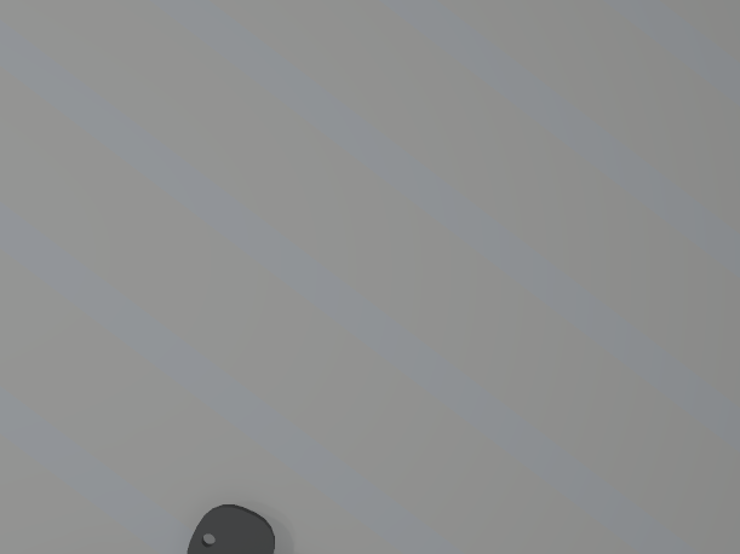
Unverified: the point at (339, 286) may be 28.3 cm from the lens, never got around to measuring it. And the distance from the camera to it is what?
around 21 cm
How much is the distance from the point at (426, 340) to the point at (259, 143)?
around 8 cm
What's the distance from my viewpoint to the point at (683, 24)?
around 21.7 cm
